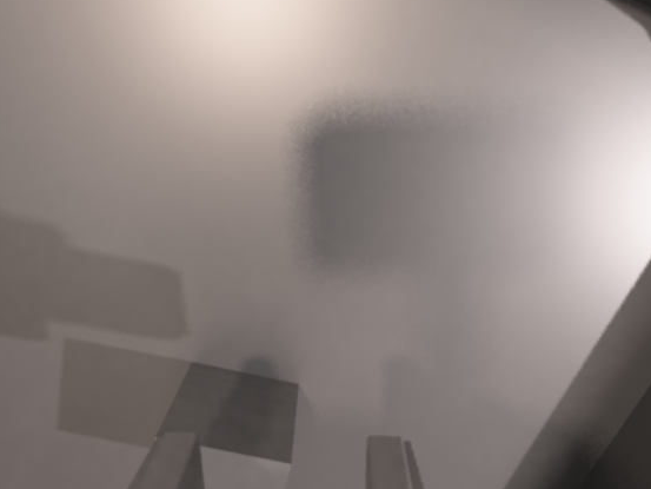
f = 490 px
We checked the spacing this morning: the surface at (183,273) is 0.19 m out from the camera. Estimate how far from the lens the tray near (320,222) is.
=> The scene depth at the tray near (320,222) is 0.183 m.
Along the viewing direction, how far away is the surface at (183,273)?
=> Relative to the camera, the surface at (183,273) sits at a depth of 0.19 m.
